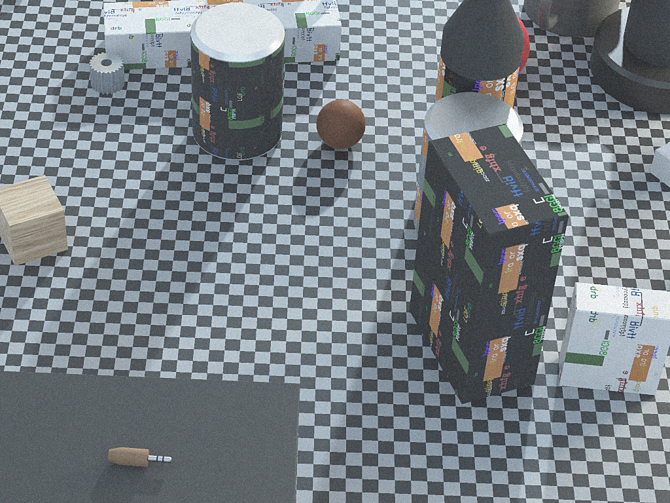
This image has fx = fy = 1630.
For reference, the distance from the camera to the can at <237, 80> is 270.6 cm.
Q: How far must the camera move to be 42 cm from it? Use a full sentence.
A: Going by the figure you gave, it's 228.6 cm.
